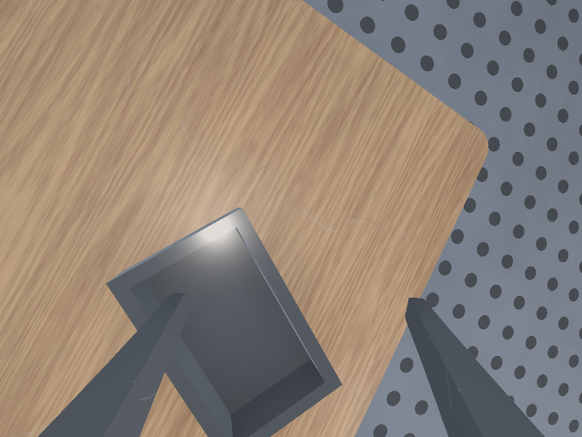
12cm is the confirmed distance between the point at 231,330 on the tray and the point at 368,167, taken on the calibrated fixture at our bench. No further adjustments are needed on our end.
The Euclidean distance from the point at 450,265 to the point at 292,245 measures 11cm.
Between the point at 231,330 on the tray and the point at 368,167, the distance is 12cm.
